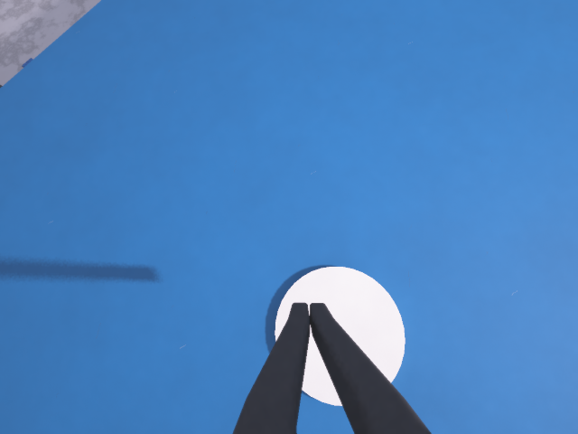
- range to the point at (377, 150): 0.242 m
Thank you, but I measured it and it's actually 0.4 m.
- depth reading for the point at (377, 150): 0.4 m
